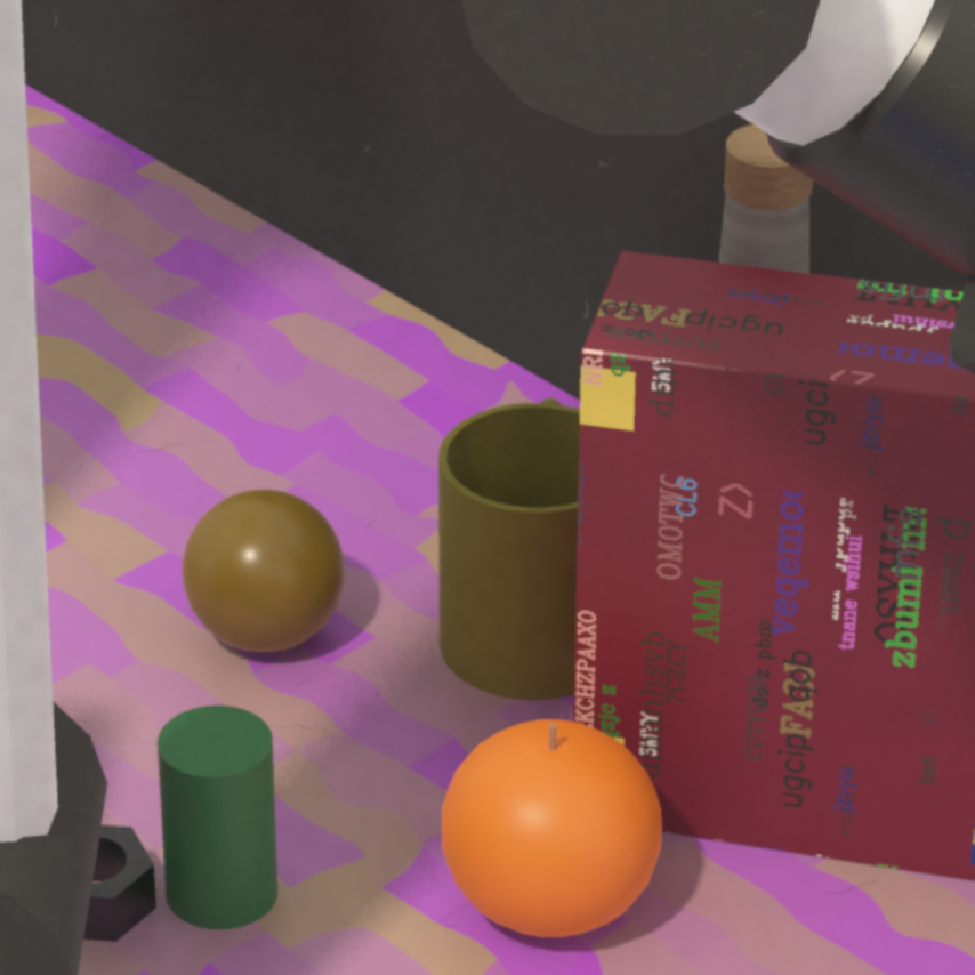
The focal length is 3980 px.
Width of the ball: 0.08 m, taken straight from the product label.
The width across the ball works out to 0.08 m.
